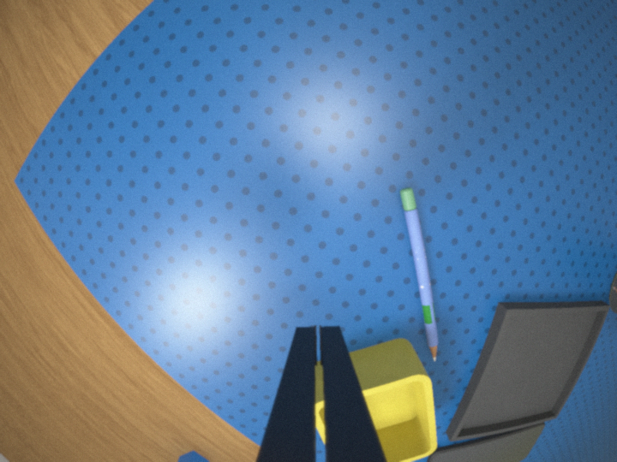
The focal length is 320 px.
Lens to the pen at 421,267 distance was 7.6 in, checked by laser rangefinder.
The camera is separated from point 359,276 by 8 in.
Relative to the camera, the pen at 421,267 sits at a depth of 7.6 in.
